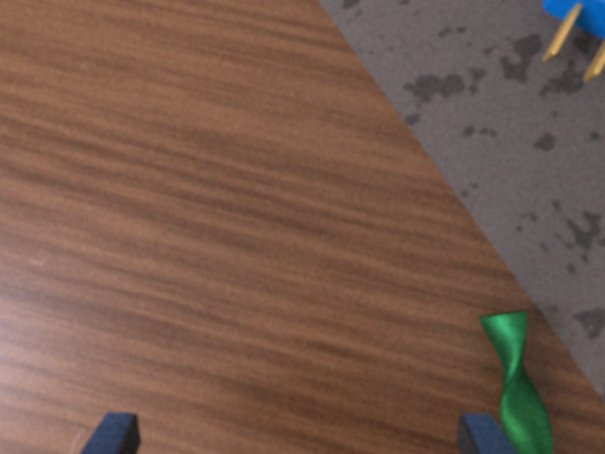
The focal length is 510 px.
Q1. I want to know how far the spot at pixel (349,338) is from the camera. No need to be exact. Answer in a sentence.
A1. The spot at pixel (349,338) is at a depth of 15 centimeters.

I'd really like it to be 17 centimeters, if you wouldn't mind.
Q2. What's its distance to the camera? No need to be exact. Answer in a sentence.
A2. The spot at pixel (349,338) is at a depth of 15 centimeters.

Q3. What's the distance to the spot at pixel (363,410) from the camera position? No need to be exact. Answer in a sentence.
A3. Seen from the camera, the spot at pixel (363,410) lies at a depth of 15 centimeters.

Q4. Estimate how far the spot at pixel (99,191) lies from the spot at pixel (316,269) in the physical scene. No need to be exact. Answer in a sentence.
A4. Between the spot at pixel (316,269) and the spot at pixel (99,191), the distance is 7 centimeters.

